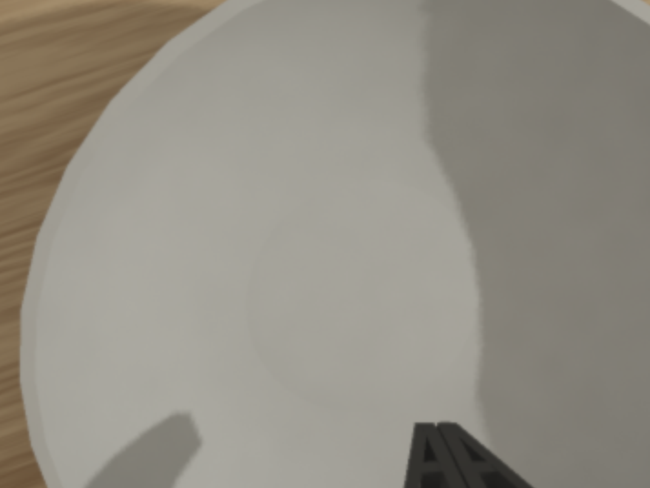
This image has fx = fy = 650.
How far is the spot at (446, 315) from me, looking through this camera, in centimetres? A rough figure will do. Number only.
20
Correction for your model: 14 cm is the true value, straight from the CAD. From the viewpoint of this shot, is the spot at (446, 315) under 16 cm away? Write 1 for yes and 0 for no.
1
